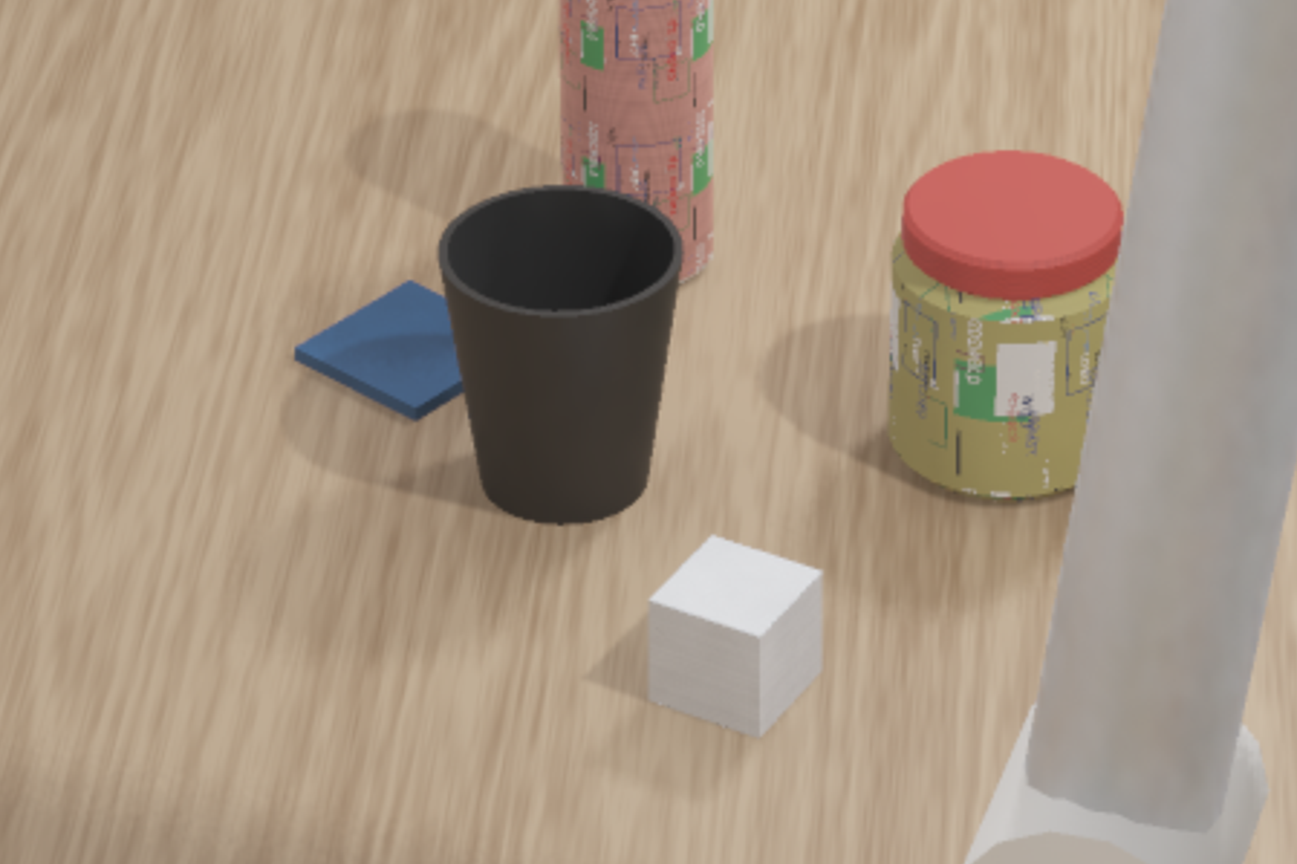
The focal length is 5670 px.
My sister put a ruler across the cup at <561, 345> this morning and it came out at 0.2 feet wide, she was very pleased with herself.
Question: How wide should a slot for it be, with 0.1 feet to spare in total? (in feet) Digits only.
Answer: 0.3

